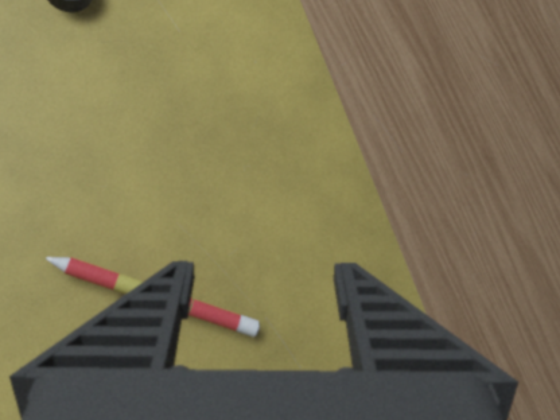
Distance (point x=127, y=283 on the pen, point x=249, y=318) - 0.06 metres
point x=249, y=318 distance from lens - 0.27 metres
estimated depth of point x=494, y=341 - 0.32 metres
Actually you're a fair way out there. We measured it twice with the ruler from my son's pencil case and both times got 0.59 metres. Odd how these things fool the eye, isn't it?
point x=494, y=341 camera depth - 0.59 metres
